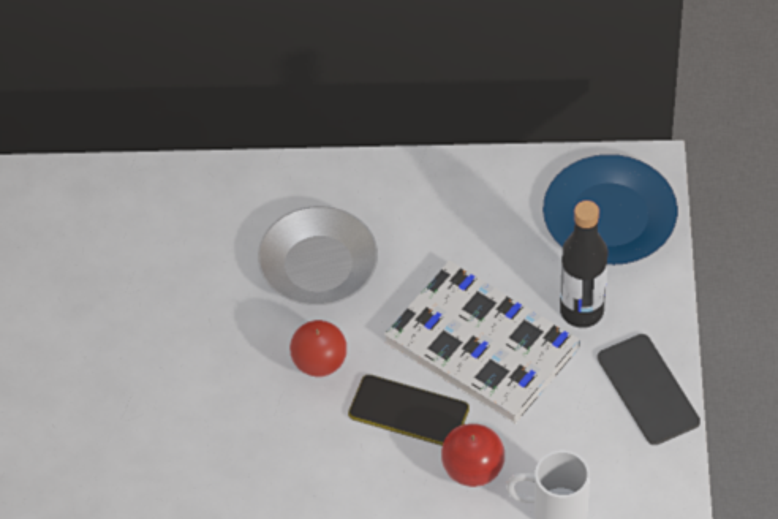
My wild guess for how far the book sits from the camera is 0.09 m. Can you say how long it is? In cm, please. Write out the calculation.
Depth ≈ 458.9 cm
Edges: (415, 299), (549, 383)
Size in the image = √((549 - 415)² + (383 - 299)²) = 158 px
Focal length ≈ 3470 px
Actual size = depth × size in the image / focal length = 458.9 × 158 / 3470 = 20.9 cm
